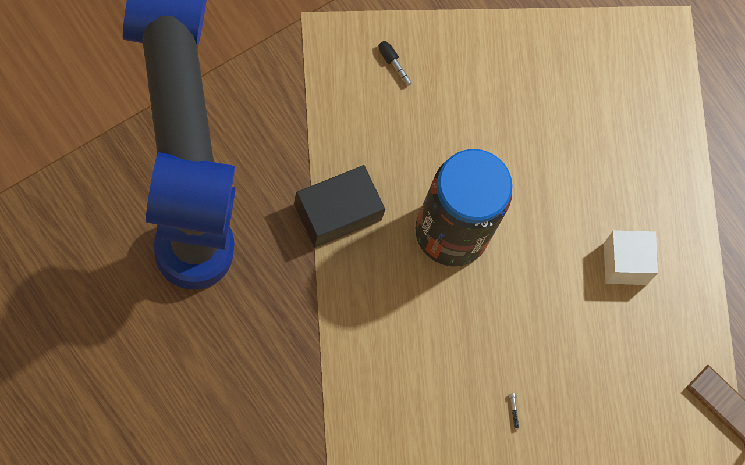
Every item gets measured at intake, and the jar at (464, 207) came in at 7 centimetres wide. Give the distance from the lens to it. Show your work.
Actual size = 7.0 cm (your figure)
Edge pixels: (428, 190), (498, 225)
Apparent size = sqrt((498 - 428)^2 + (225 - 190)^2) = 78 px
Focal length: about 1890 px
Distance = focal length * actual size / apparent size = 1890 * 7.0 / 78 = 169.6 cm
